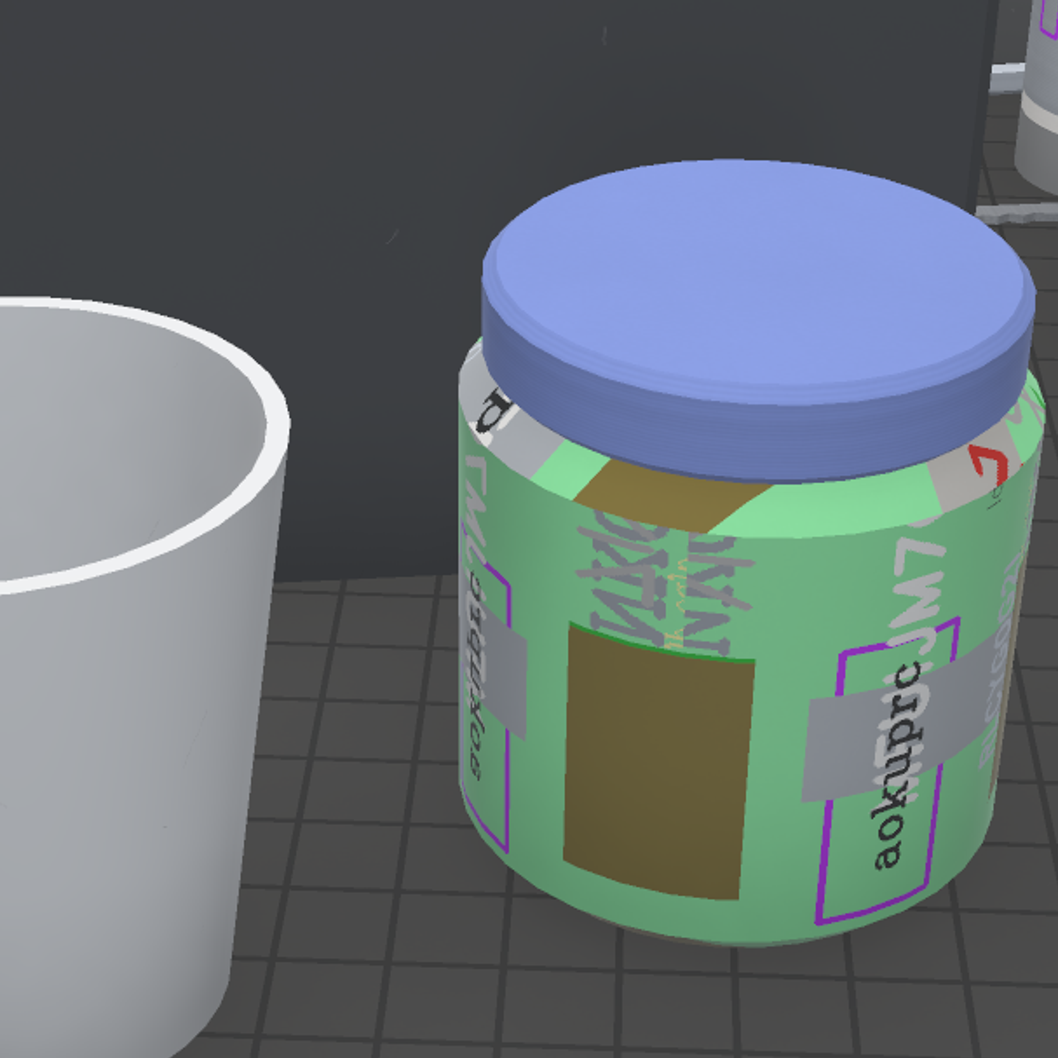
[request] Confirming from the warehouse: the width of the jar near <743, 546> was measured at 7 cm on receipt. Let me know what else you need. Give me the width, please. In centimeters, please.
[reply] 7
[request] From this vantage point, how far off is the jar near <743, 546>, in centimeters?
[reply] 30
